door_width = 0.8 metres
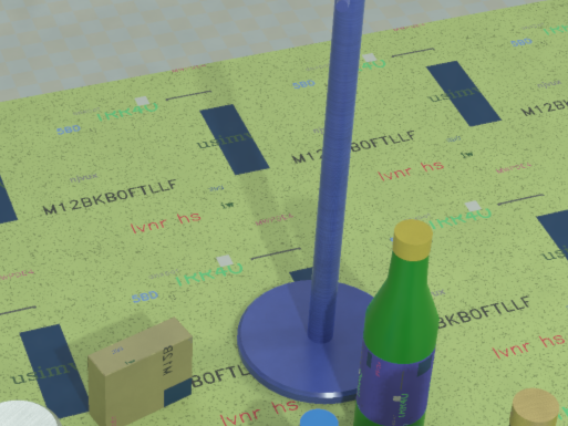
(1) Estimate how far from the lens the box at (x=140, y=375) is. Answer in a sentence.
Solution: The camera is 1.48 metres from the box at (x=140, y=375).
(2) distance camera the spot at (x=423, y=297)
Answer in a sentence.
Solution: The depth is 1.39 metres.
